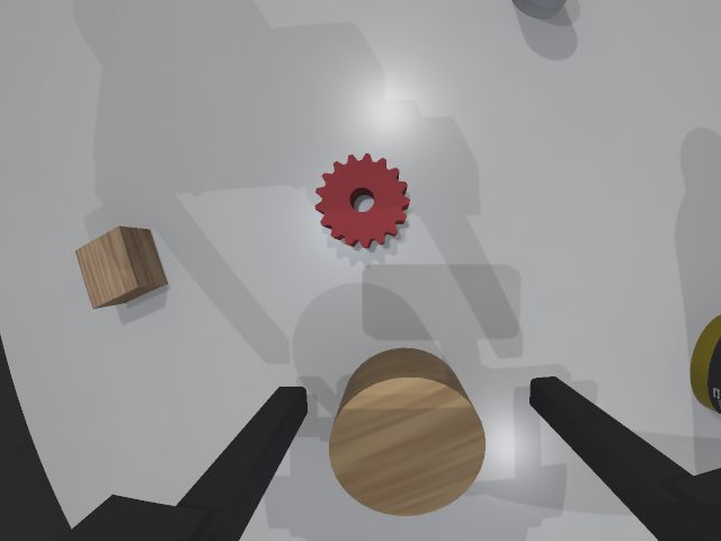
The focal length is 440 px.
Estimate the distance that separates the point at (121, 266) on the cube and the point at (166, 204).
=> Somewhere around 3.9 cm.
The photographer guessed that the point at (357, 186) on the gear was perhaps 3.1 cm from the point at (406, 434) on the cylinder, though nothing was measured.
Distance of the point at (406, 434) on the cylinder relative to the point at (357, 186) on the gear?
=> Looks like 8.8 cm.
